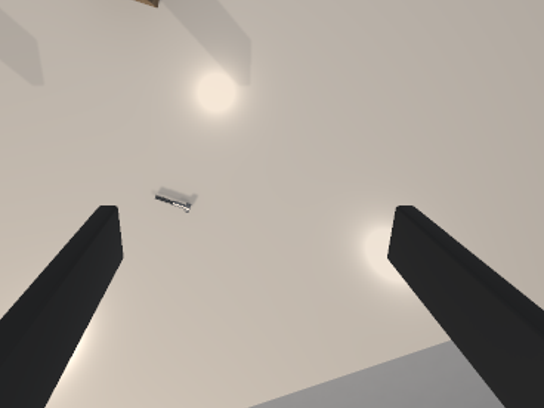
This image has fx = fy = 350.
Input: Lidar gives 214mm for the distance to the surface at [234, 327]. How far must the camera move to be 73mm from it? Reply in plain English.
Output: It works out to 141mm.
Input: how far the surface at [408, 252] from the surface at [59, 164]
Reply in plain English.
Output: As the crow flies, the surface at [408, 252] to the surface at [59, 164] is 160mm.
